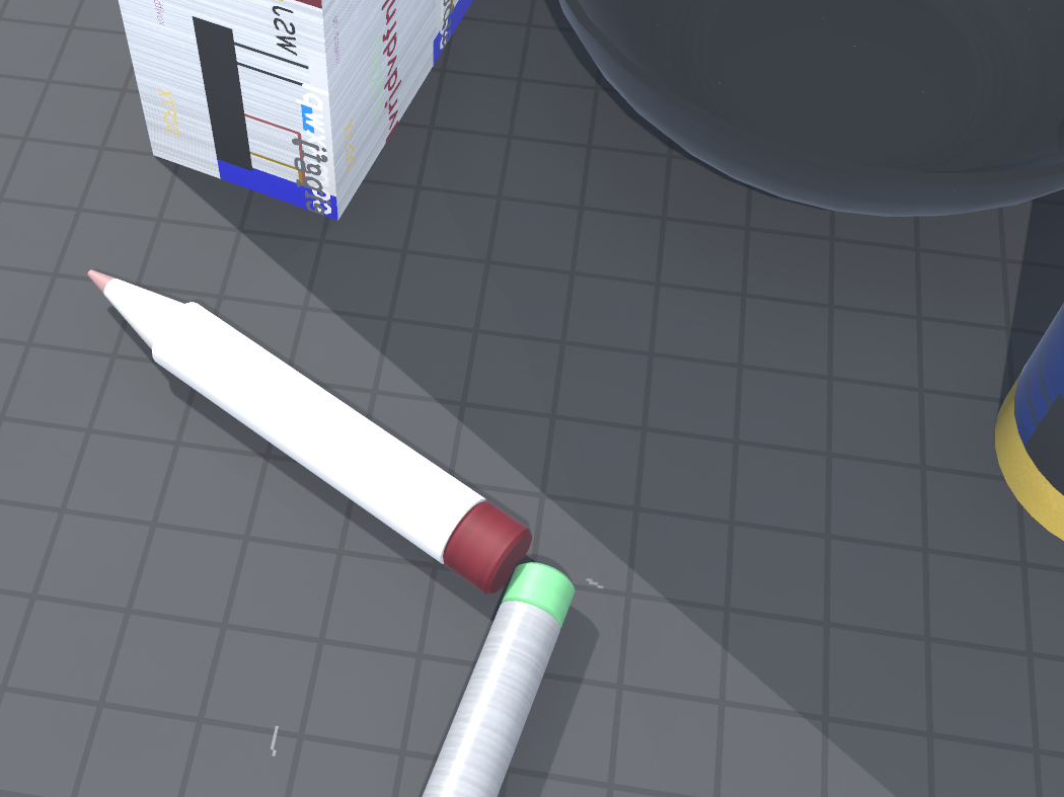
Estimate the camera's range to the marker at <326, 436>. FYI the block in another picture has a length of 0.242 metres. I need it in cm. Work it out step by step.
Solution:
Actual size ≈ 1.8 cm
Opposite edges: (282, 449), (324, 390)
Size in pixels = sqrt((324 - 282)^2 + (449 - 390)^2) = 72 px
Focal length ≈ 1480 px
Depth = focal length * actual size / size in pixels = 1480 * 1.8 / 72 = 37.0 cm
